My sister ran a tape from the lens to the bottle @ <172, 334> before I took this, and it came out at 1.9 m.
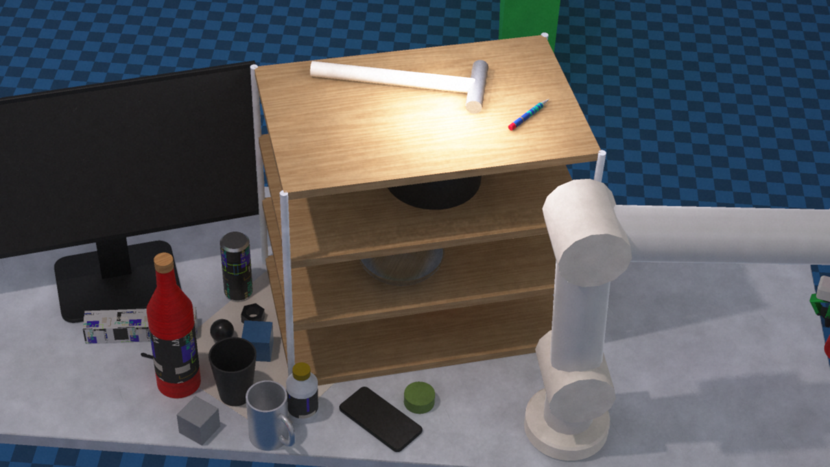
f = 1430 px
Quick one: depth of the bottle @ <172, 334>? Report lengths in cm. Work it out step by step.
Depth ≈ 190.0 cm (your figure)
Answer: 190.0 cm
